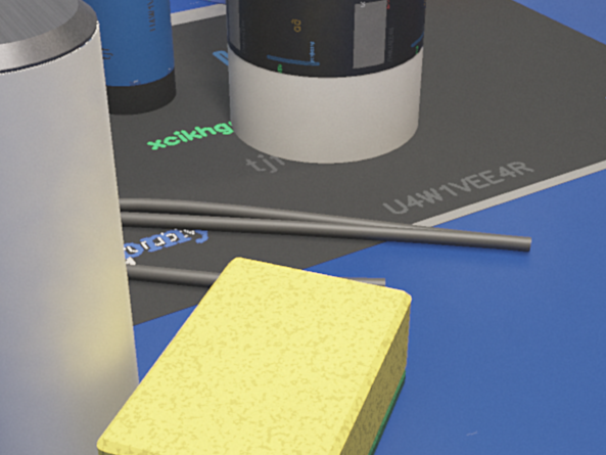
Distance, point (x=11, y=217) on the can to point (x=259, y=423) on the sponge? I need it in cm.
8.1
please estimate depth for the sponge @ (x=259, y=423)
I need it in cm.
27.4
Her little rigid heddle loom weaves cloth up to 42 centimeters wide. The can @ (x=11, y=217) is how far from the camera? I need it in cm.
25
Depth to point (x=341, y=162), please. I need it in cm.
46.5
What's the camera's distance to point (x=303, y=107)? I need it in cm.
45.2
